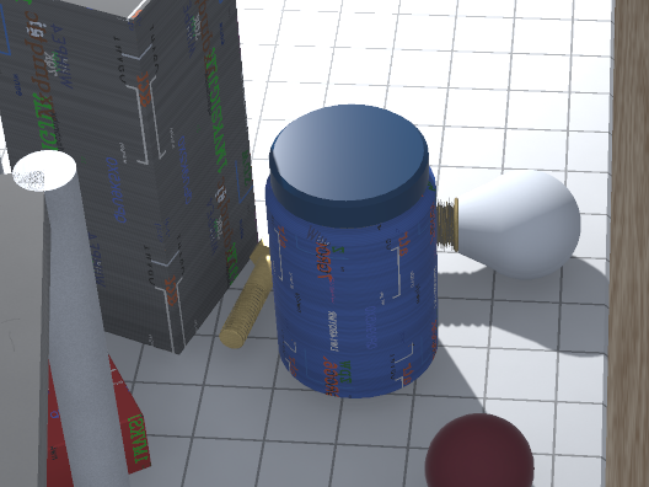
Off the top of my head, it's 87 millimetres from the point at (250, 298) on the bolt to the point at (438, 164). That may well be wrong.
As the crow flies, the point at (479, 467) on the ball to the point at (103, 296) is 203 millimetres.
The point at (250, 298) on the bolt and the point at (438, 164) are 138 millimetres apart.
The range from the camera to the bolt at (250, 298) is 943 millimetres.
